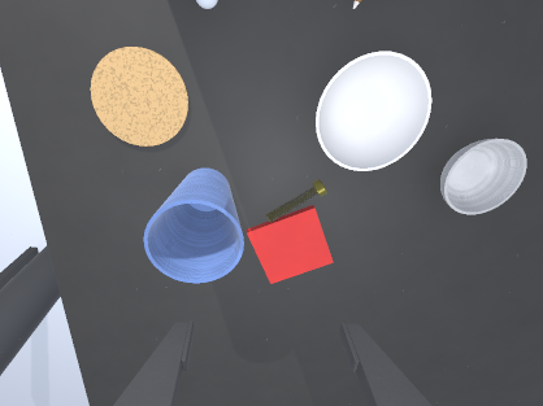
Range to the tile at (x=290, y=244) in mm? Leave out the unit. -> 352
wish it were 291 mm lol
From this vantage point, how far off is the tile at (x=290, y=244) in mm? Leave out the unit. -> 352
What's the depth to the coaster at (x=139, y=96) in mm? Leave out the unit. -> 259
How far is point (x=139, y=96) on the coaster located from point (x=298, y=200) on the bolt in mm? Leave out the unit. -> 196
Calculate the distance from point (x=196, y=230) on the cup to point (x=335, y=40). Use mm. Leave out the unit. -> 230
